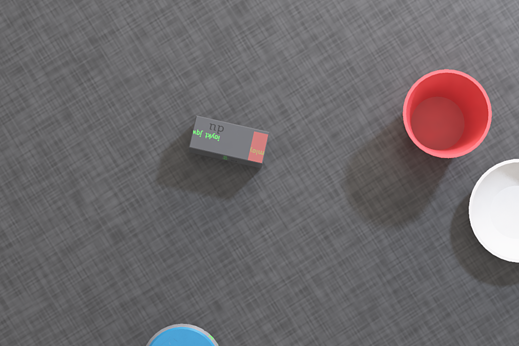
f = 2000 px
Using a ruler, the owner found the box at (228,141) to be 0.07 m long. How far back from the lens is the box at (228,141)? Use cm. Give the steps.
Physical size ≈ 7.0 cm (as stated)
Edges: (192, 133), (264, 150)
Size in pixels = √((264 - 192)² + (150 - 133)²) = 74 px
Depth = focal length · physical size / size in pixels = 2000 · 7.0 / 74 = 189.2 cm
